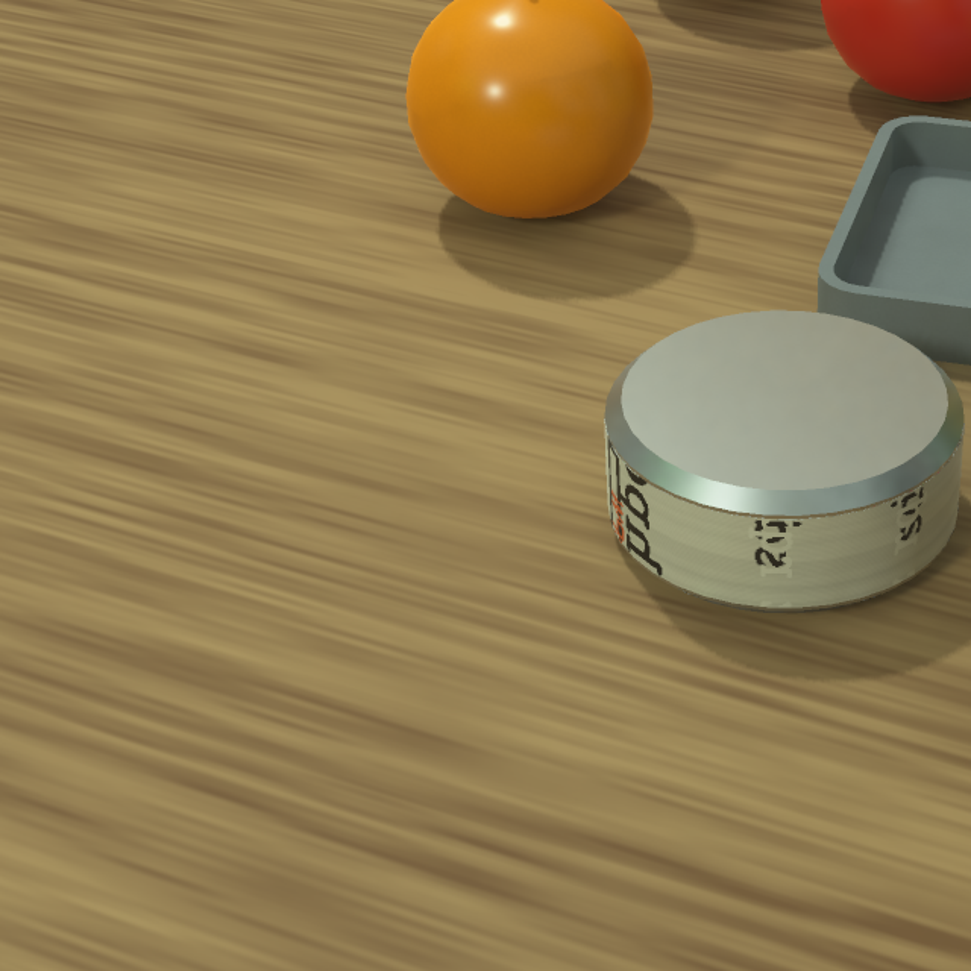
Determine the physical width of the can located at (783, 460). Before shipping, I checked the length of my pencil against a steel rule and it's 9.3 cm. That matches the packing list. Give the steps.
Depth ~ 51.6 cm
Endpoints: (606, 461), (961, 461)
Size in the image = 961 - 606 = 355 px
Focal length ~ 2230 px
Physical size = depth * size in the image / focal length = 51.6 * 355 / 2230 = 8.2 cm
